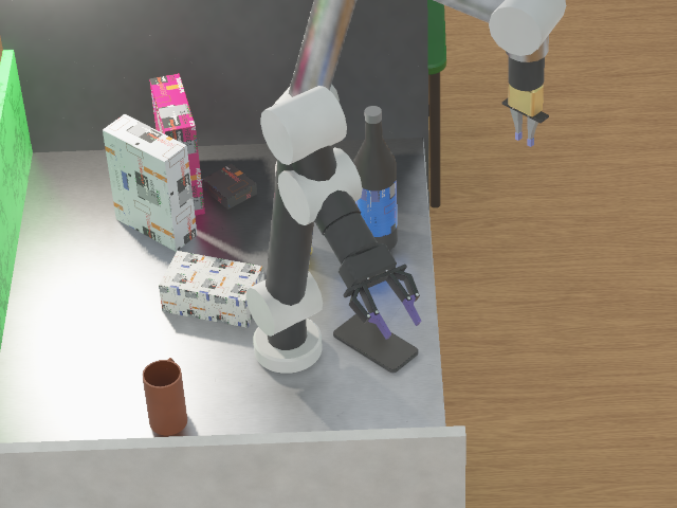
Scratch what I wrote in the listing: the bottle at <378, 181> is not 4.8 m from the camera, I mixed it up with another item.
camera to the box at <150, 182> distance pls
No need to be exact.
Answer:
3.5 m
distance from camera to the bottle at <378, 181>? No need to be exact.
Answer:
3.5 m
